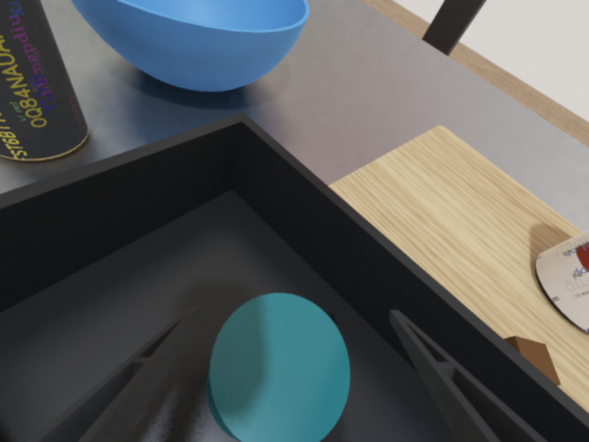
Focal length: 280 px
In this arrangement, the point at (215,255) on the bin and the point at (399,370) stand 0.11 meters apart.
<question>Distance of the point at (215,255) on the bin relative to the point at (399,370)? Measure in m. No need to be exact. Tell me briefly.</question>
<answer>From what you told me, 0.11 meters.</answer>
